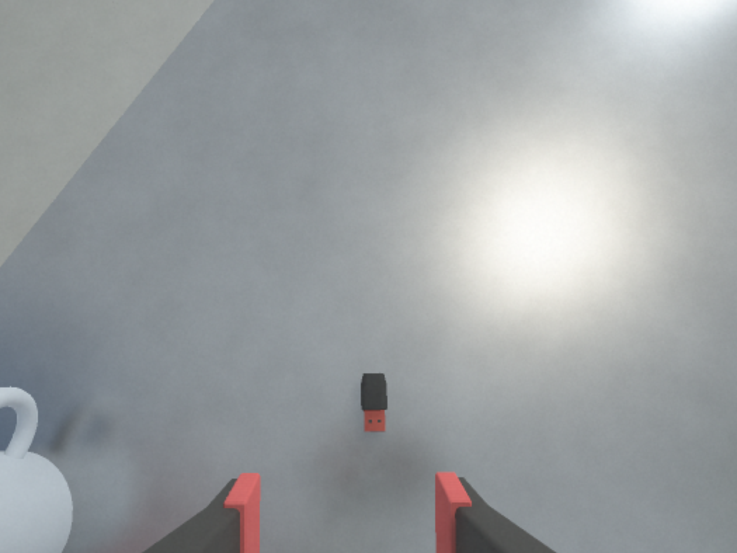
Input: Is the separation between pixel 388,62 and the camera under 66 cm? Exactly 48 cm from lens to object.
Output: yes
